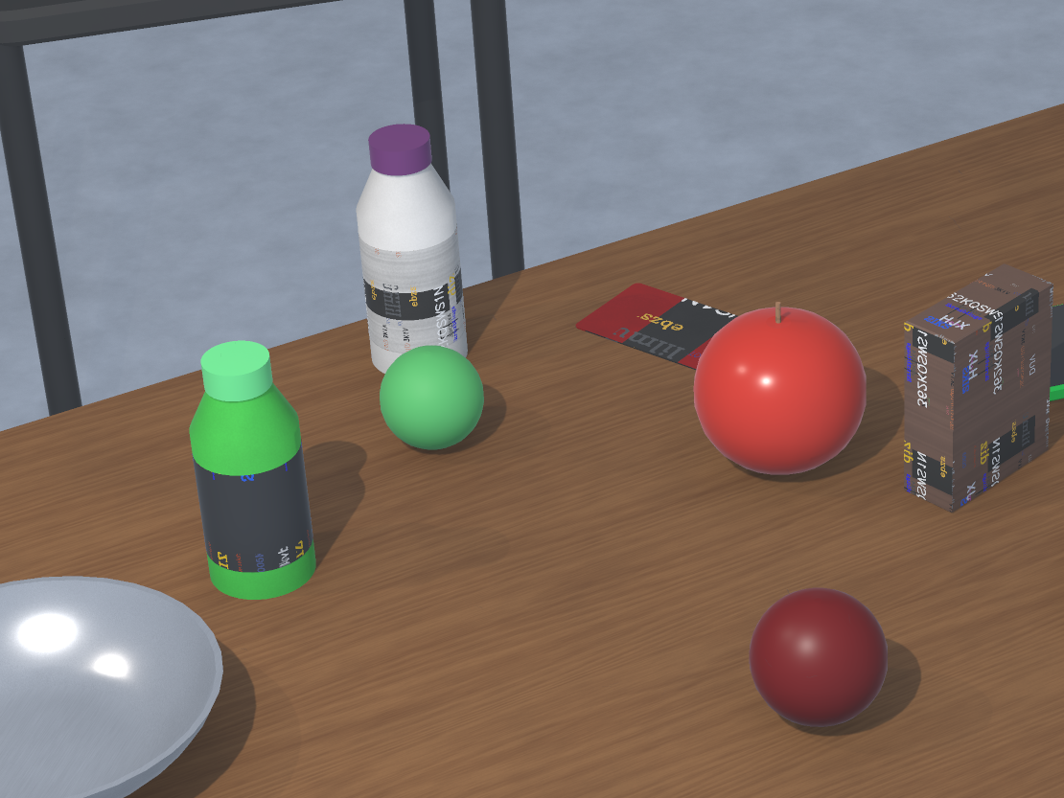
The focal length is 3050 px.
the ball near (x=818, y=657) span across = 0.2 feet
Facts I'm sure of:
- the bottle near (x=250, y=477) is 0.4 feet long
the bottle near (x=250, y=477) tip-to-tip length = 0.4 feet
